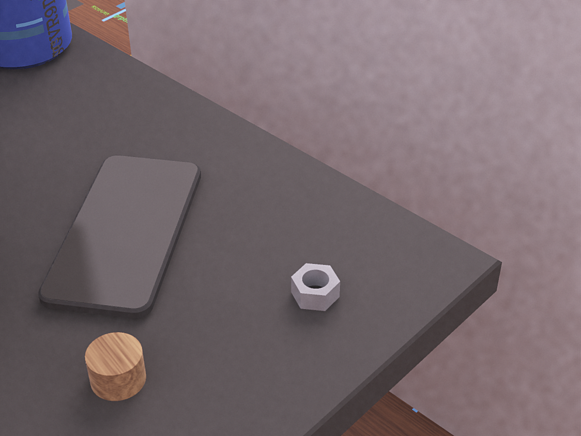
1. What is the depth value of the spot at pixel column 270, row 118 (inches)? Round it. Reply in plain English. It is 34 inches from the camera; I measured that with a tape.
34 inches.
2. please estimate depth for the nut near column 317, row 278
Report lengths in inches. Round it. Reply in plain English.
The camera is 17 inches from the nut near column 317, row 278.
